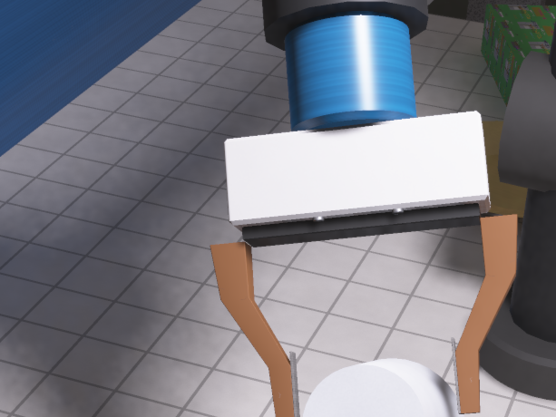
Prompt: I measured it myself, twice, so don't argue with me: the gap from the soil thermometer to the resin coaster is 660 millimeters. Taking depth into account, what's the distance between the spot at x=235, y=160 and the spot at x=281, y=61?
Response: Roughly 958 millimeters.

